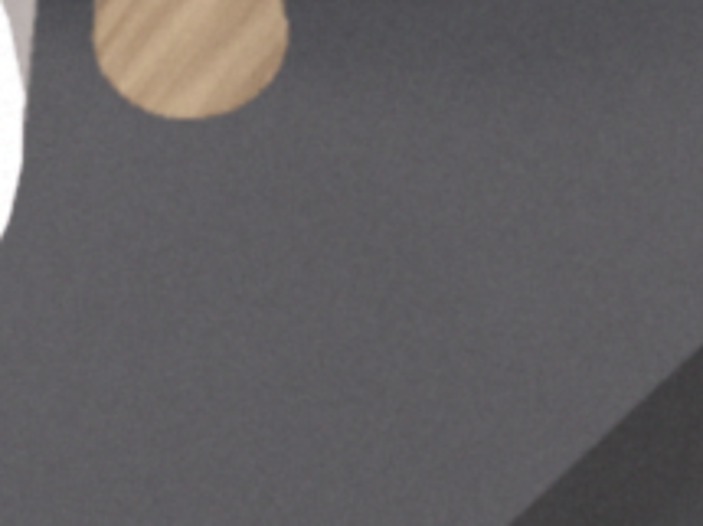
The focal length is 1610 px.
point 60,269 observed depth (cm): 25
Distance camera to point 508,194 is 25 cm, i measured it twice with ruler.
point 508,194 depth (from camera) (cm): 25
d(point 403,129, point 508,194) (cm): 2
